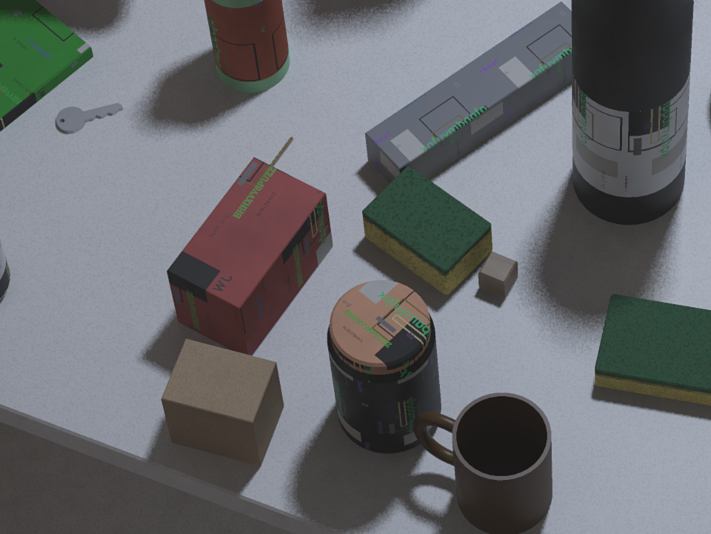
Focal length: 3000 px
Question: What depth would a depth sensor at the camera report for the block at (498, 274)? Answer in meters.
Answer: 2.3

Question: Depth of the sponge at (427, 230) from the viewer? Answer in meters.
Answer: 2.31

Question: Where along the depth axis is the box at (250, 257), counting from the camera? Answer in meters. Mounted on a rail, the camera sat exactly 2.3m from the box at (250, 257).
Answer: 2.3

